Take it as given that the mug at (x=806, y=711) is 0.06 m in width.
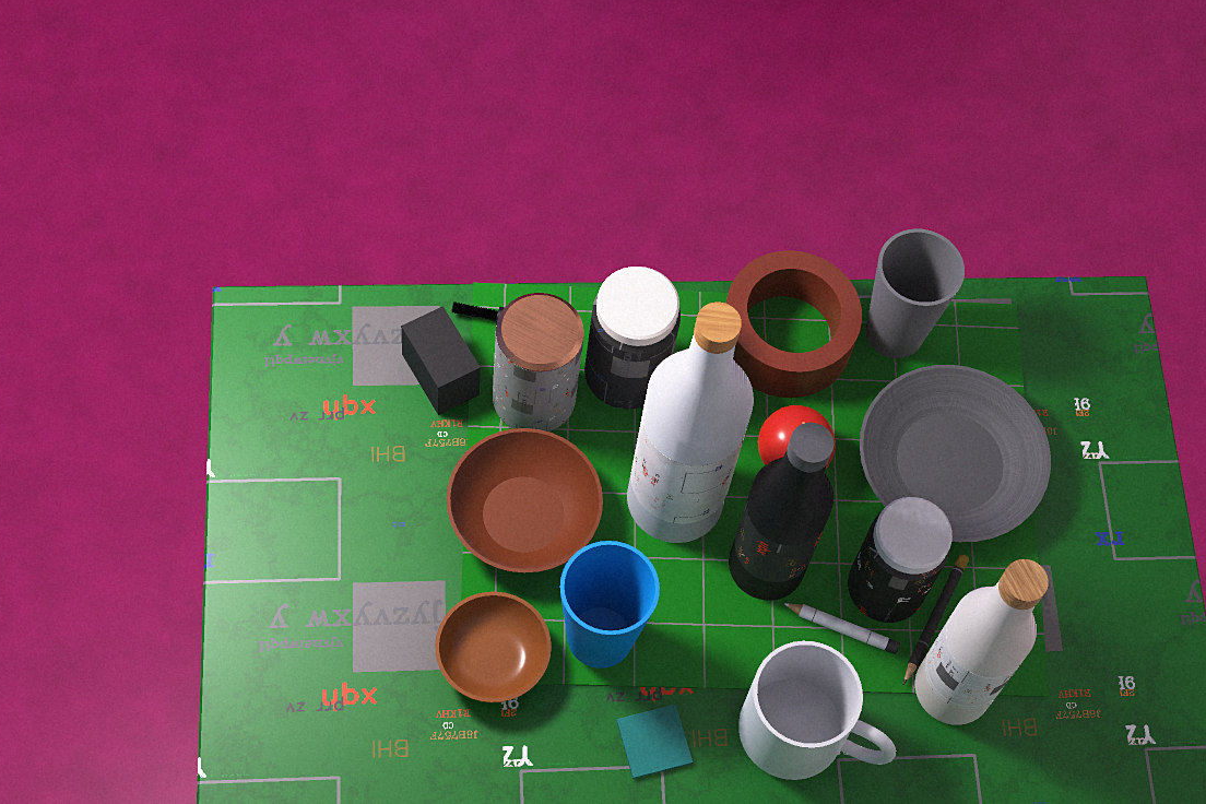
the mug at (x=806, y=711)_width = 0.06 m
